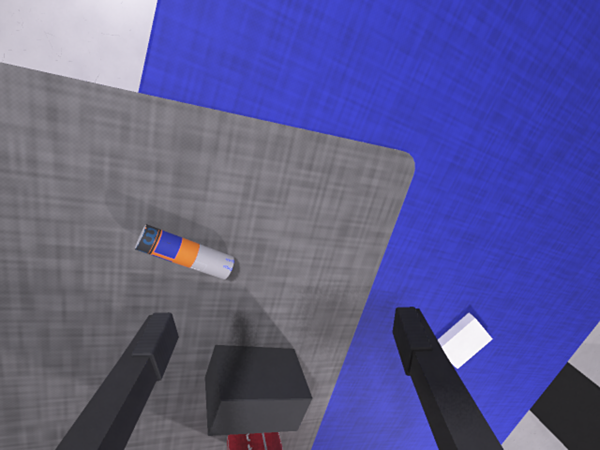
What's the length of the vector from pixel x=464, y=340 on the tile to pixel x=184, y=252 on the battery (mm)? Approximately 326 mm.
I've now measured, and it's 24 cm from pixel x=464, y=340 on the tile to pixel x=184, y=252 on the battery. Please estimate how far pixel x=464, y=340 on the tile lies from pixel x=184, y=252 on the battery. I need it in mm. It's 240 mm, as stated.
